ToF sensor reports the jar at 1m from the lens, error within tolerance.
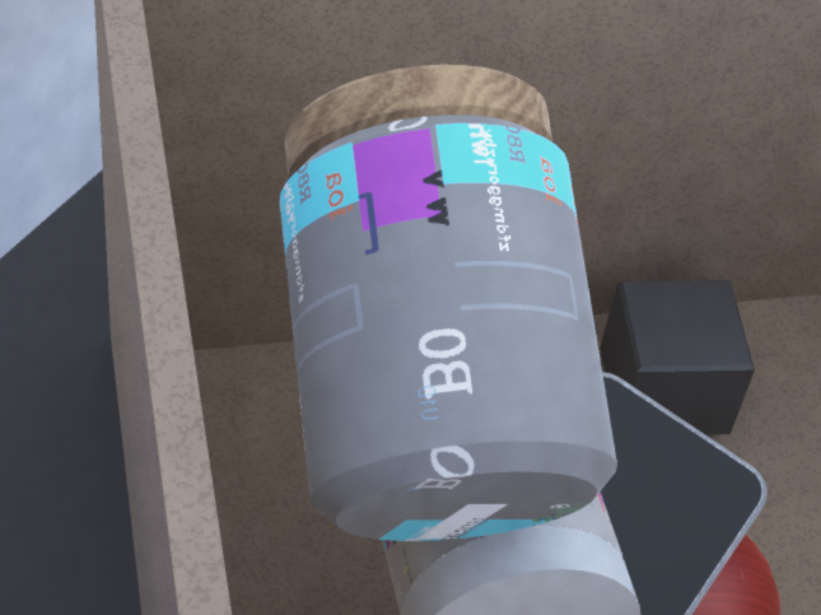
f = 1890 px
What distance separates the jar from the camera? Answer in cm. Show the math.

Depth = 100.0 cm (from the question)
No estimate is needed, so the answer is 100.0 cm.
